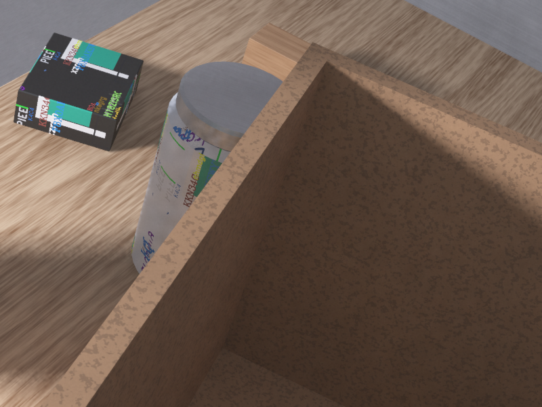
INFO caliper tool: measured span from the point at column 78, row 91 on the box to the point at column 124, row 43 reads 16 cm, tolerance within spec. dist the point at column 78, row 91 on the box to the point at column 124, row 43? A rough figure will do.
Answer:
16 cm
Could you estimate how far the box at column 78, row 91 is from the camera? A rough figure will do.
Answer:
around 93 cm
